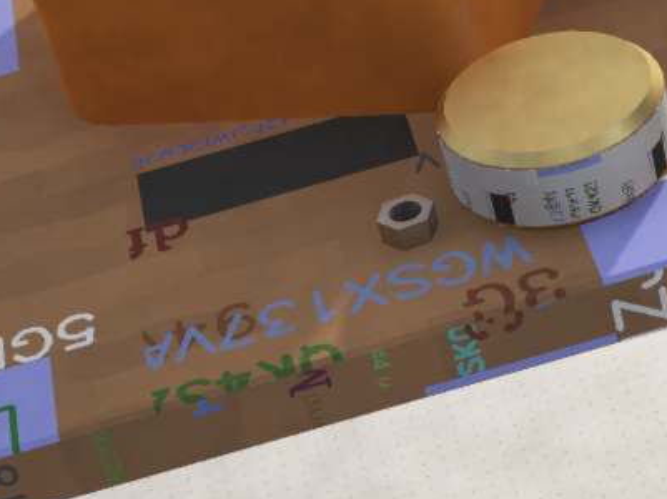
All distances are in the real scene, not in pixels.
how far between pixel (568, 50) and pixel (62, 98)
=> Around 23.7 centimetres.
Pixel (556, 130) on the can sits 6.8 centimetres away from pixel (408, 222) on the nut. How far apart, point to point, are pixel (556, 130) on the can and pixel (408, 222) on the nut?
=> I get 6.8 centimetres.
